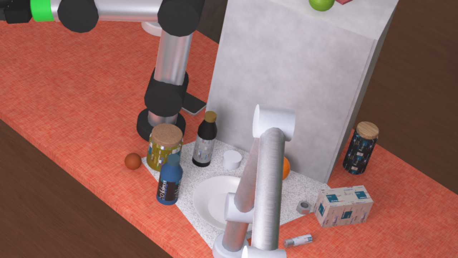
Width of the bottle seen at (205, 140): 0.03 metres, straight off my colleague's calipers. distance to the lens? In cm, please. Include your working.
Physical size = 3.0 cm (as stated)
Edges: (196, 137), (215, 141)
Size in pixels = √((215 - 196)² + (141 - 137)²) = 19 px
Focal length ≈ 790 px
Depth = focal length · physical size / size in pixels = 790 · 3.0 / 19 = 124.7 cm
